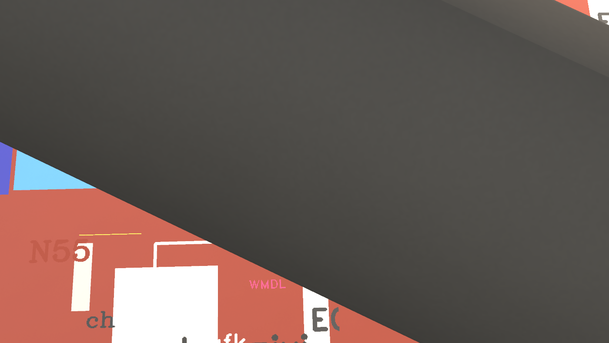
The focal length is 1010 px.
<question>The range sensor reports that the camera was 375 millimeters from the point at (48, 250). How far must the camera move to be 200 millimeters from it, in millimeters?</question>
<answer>175 millimeters.</answer>
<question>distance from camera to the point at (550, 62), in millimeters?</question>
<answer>About 91 millimeters.</answer>
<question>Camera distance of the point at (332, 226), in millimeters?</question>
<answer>About 92 millimeters.</answer>
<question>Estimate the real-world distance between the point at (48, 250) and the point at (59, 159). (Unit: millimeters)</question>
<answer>About 285 millimeters.</answer>
